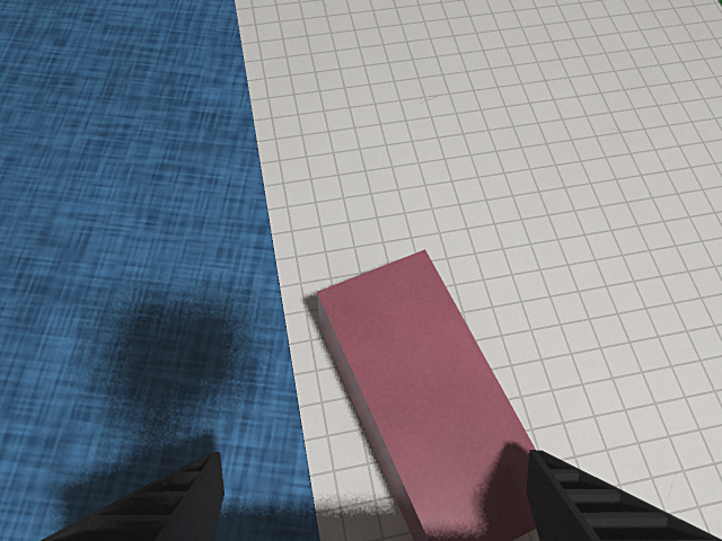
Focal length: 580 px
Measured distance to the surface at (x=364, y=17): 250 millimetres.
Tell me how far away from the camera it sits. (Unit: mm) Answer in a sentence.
The stated value is 250 millimetres.
